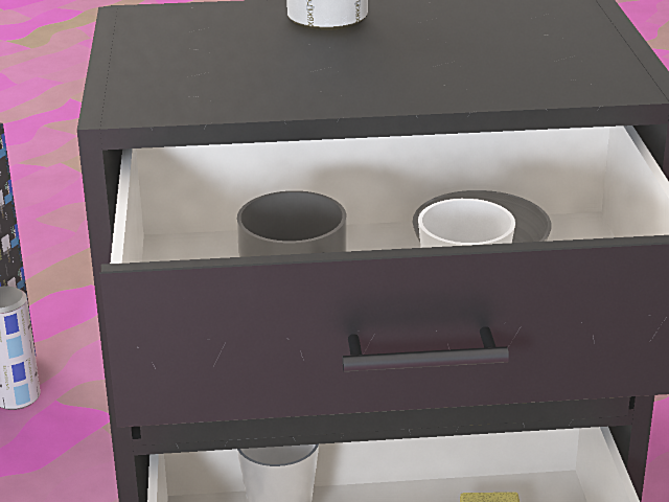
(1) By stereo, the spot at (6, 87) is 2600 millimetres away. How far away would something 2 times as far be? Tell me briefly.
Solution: That comes to 5200 millimetres.
